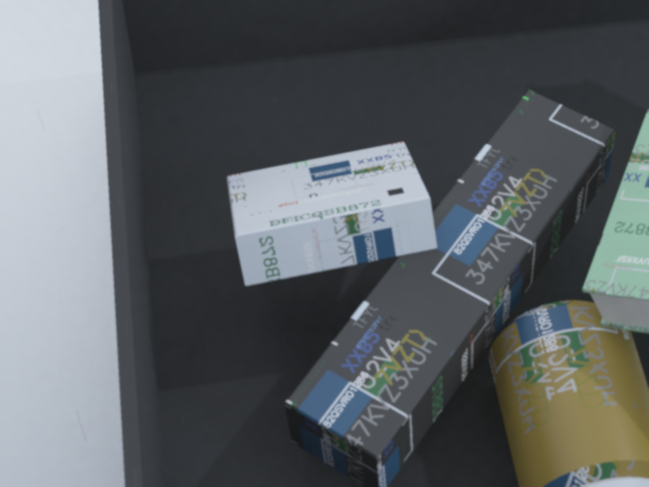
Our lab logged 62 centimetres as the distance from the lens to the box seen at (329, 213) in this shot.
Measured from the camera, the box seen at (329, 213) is 62 centimetres away.
